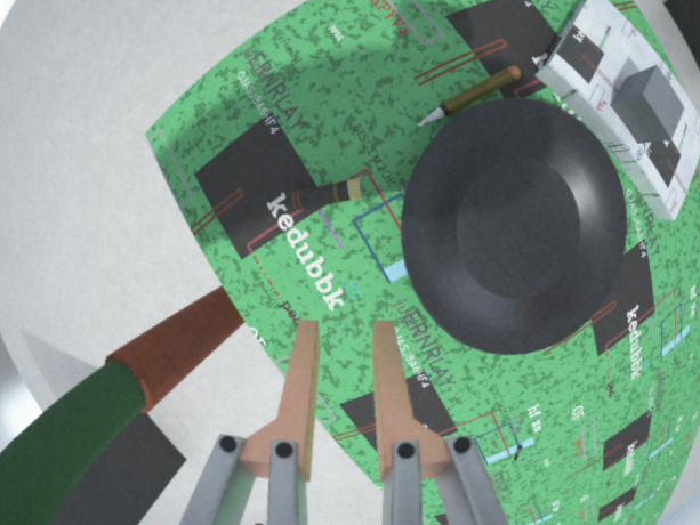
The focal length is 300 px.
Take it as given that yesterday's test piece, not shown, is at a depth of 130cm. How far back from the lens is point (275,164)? ~21.4cm
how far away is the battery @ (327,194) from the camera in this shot ~20cm
